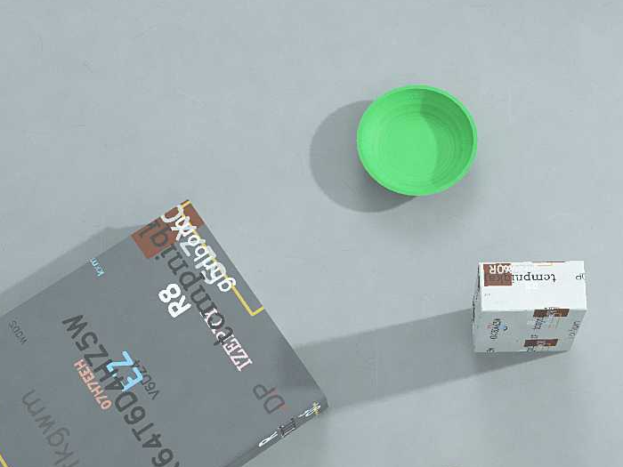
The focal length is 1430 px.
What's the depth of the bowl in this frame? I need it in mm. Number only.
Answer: 1026
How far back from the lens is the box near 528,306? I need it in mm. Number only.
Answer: 887
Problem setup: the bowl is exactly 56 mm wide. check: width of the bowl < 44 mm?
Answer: nope
